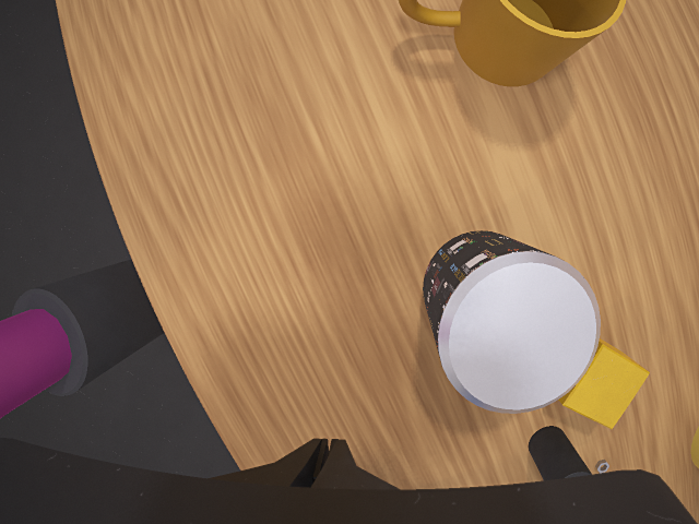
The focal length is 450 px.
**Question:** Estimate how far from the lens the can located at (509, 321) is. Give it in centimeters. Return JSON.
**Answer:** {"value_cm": 17.7}

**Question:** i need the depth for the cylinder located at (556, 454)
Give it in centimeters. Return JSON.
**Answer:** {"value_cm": 26}

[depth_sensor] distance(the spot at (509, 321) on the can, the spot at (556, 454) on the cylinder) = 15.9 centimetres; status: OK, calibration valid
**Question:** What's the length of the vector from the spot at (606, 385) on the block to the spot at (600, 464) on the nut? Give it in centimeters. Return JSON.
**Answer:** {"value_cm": 10.9}

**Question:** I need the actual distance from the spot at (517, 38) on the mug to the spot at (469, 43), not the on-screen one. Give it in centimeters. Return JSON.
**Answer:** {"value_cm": 5.9}

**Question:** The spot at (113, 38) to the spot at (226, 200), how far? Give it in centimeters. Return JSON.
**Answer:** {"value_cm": 17}

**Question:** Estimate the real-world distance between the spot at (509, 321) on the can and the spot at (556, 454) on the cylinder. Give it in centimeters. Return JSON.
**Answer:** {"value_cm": 15.9}

